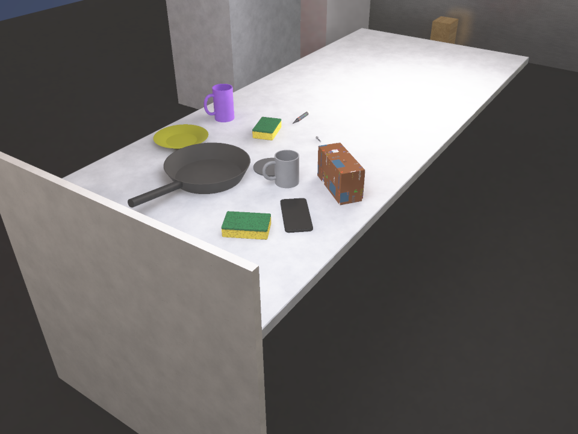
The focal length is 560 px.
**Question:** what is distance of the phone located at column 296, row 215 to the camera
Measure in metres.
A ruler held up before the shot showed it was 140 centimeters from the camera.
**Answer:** 1.4m

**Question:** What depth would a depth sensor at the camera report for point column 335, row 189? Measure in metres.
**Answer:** Around 1.463m

